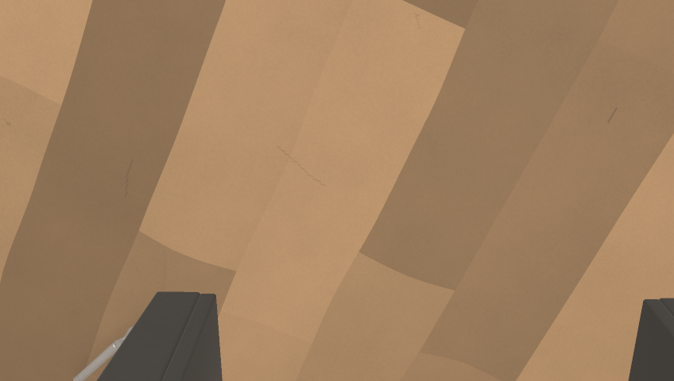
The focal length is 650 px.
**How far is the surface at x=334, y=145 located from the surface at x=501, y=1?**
~64 mm

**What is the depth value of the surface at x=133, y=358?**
~81 mm

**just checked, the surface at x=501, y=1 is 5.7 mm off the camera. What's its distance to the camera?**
That 5.7 mm doesn't fit this picture. I'd estimate 186 mm.

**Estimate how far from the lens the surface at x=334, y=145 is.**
~200 mm

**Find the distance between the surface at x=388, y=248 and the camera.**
~211 mm

